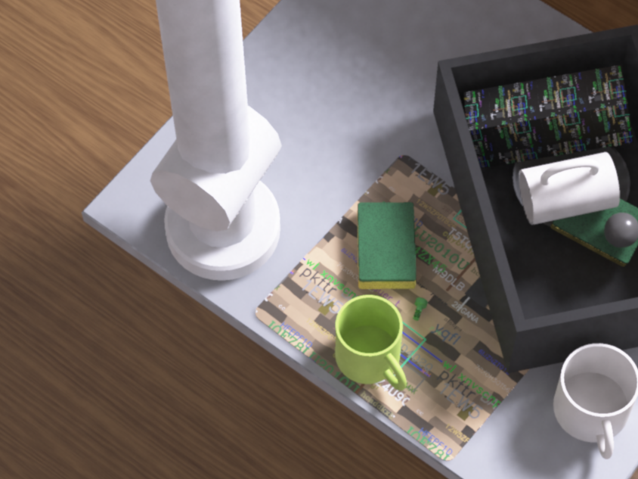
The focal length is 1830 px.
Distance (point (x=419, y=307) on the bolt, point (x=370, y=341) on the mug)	8cm
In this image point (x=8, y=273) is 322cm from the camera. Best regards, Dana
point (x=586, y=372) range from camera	222cm
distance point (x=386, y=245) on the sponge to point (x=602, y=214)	27cm
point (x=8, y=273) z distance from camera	322cm
